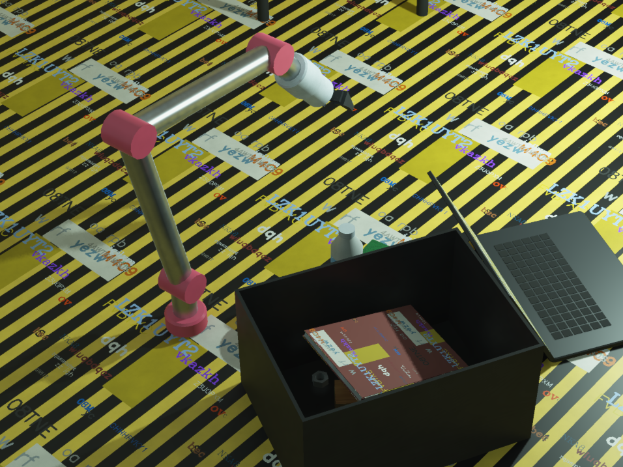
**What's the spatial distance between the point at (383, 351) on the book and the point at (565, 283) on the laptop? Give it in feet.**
1.5 feet

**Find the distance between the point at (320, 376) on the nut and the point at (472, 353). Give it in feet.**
0.9 feet

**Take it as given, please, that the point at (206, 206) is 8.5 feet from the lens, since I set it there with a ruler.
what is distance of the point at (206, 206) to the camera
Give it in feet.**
8.5 feet

